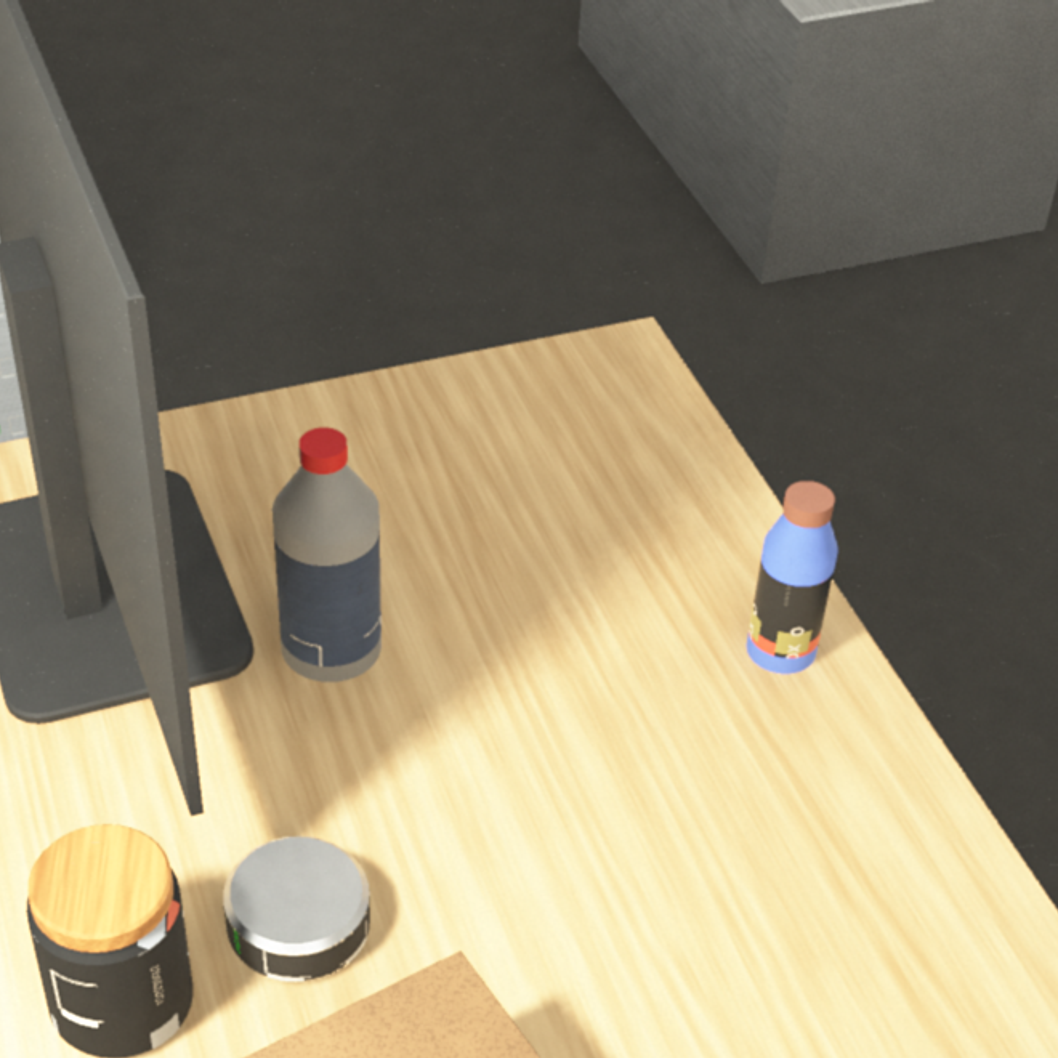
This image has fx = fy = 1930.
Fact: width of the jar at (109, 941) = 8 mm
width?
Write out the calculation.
8 mm can't be right, so I'll go by the picture.
Depth ≈ 102.7 cm
Edge pixels: (36, 956), (185, 926)
Span in pixels = √((185 − 36)² + (956 − 926)²) = 152 px
True span = depth × span in pixels / focal length = 102.7 × 152 / 1930 = 8.1 cm
